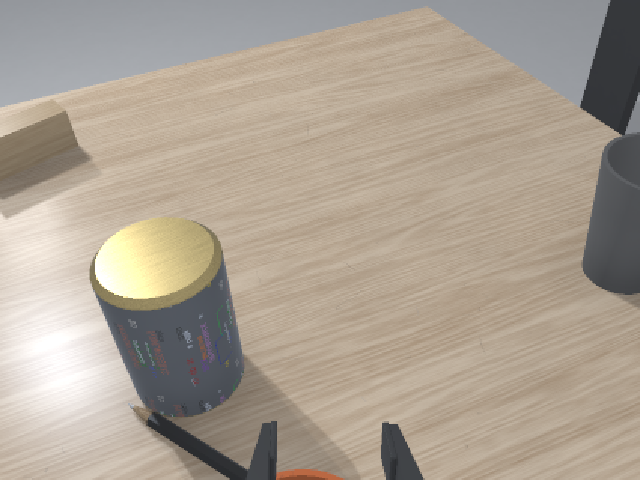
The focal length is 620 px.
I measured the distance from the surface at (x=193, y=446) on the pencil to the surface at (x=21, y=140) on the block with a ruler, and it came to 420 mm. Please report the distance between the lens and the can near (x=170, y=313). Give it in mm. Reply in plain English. The depth is 359 mm.
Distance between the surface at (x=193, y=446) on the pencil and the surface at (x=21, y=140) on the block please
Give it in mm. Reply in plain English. It comes to 420 mm.
